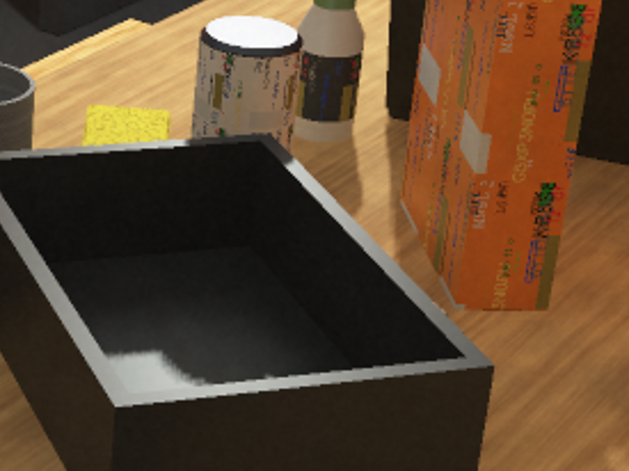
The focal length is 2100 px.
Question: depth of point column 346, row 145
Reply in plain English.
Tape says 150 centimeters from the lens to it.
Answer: You said it's 150 centimeters.

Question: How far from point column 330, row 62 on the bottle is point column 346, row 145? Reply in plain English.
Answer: 6.3 centimeters

